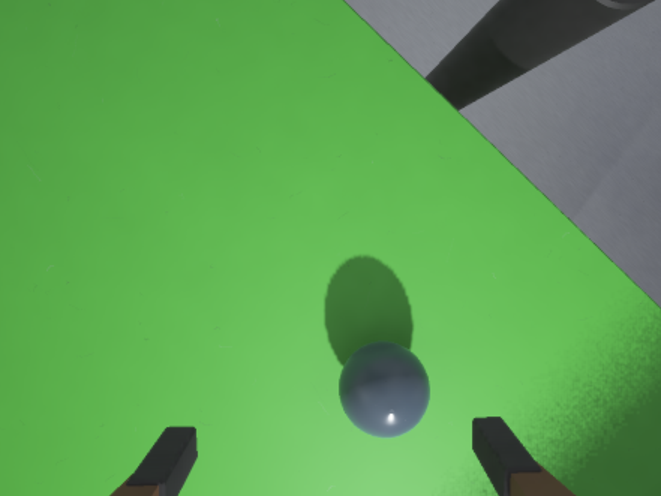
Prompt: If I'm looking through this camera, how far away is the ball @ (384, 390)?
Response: Approximately 304 mm

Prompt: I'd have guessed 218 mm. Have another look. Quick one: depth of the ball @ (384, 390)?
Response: Approximately 304 mm

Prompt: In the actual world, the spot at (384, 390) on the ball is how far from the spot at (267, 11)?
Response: Approximately 305 mm

